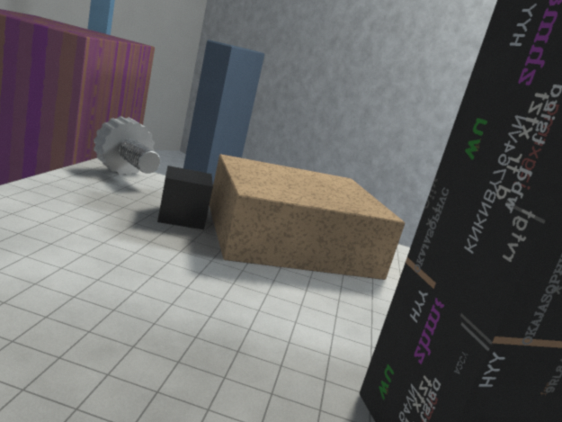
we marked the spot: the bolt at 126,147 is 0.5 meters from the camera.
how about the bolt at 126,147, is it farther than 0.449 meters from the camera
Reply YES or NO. YES
